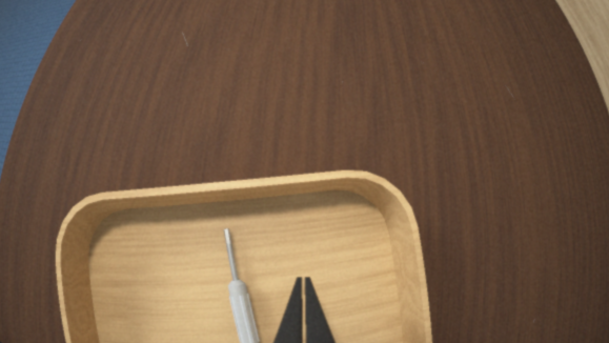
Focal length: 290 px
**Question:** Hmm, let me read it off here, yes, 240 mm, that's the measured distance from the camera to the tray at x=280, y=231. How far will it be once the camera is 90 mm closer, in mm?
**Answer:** 150 mm

